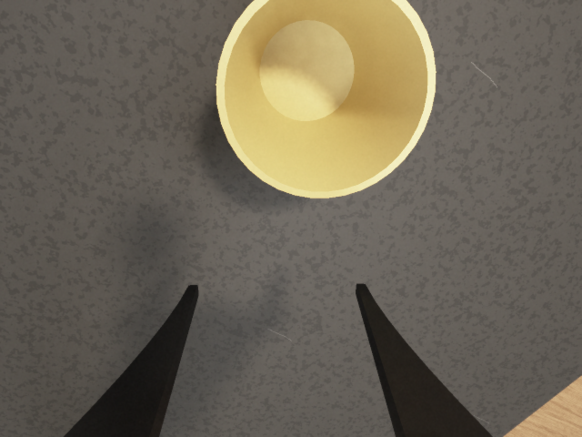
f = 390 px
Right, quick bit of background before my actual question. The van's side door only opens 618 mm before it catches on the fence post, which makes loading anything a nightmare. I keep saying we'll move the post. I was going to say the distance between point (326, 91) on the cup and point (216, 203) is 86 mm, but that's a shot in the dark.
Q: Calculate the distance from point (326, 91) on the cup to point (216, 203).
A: 98 mm or so.
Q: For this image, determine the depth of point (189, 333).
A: Estimated at 300 mm.
